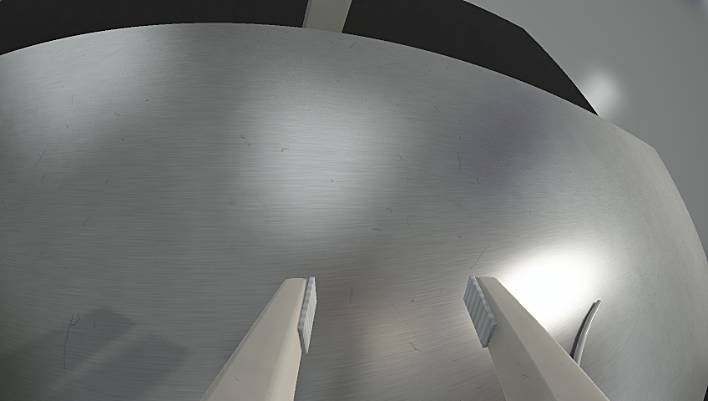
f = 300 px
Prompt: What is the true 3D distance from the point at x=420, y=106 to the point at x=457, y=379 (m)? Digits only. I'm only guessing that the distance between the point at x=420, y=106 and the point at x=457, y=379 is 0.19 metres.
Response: 0.188

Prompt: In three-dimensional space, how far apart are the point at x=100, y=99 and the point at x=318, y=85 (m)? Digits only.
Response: 0.156

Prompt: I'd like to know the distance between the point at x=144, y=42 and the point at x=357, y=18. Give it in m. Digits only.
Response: 2.472

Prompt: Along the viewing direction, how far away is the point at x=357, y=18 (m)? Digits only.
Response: 2.202

